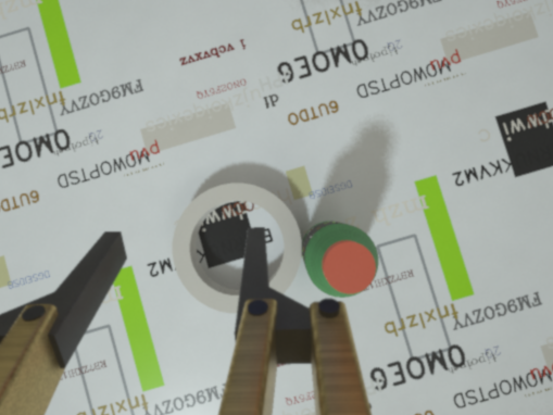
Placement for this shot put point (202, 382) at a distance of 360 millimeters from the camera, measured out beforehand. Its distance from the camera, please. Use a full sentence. The depth of point (202, 382) is 360 millimeters.
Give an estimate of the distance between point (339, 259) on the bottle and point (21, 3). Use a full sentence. The straight-line distance between point (339, 259) on the bottle and point (21, 3) is 361 millimeters.
